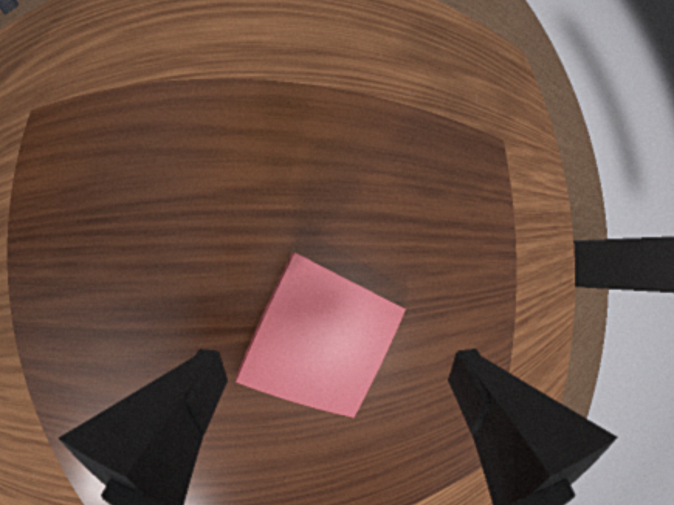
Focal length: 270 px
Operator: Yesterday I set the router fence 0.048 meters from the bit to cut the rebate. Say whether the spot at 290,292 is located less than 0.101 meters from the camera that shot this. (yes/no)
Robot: no
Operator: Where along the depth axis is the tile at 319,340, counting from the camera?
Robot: ~0.125 meters
